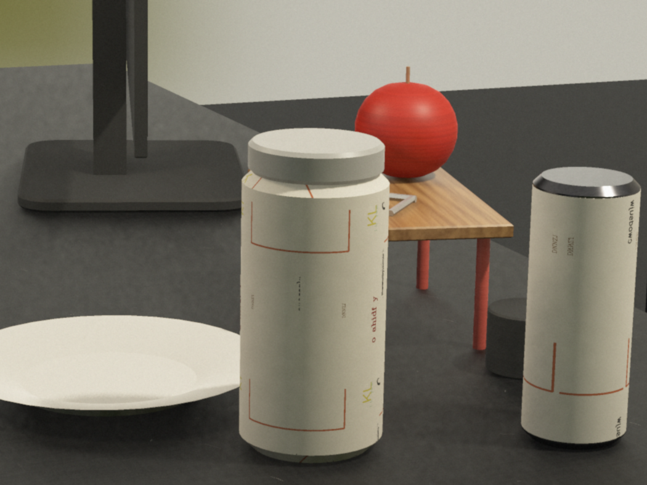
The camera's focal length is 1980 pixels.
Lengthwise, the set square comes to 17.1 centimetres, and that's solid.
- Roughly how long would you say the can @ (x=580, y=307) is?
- 14 centimetres
